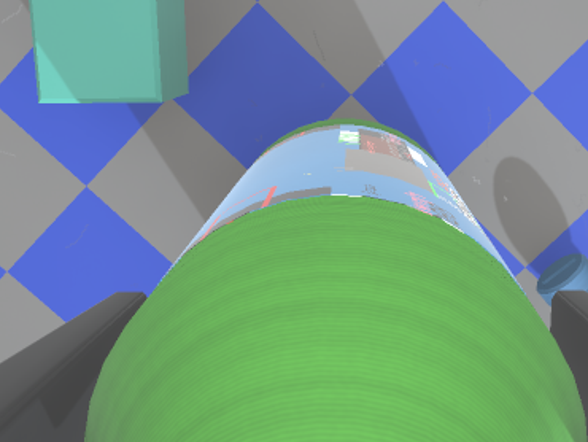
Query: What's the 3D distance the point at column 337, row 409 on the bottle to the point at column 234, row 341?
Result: about 14 millimeters
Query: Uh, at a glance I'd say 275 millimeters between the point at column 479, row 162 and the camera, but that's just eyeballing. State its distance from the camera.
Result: about 192 millimeters
